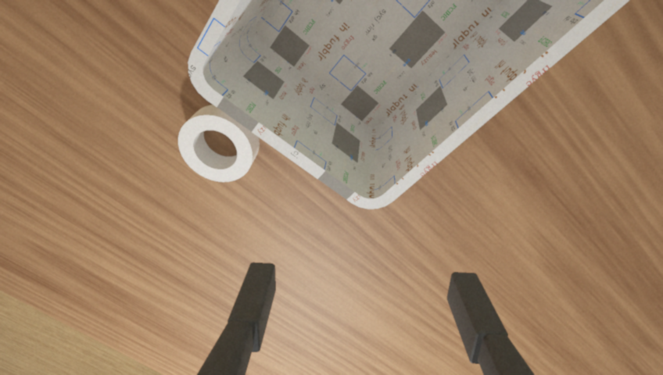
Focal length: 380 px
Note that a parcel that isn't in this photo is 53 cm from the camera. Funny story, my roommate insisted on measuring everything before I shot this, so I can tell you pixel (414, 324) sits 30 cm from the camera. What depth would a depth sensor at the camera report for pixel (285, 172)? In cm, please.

23.1 cm

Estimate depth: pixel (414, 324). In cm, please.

30 cm

